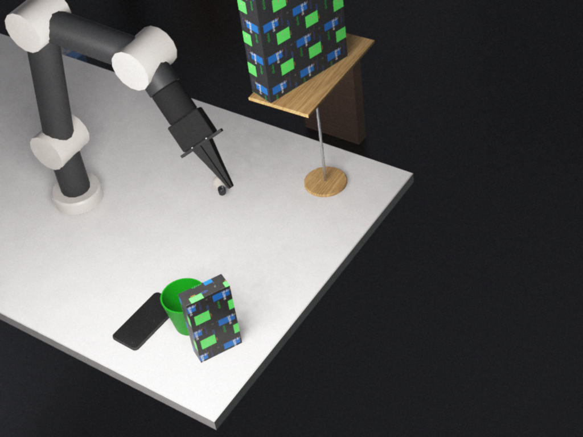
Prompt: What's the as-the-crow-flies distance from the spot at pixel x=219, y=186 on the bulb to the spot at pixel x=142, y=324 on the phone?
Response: 0.4 m

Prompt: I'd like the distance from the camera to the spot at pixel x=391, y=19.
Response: 4.39 m

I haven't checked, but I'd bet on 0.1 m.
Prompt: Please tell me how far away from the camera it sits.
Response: 4.39 m

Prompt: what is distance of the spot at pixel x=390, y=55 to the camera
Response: 4.21 m

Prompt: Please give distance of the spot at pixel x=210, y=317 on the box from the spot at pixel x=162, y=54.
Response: 0.51 m

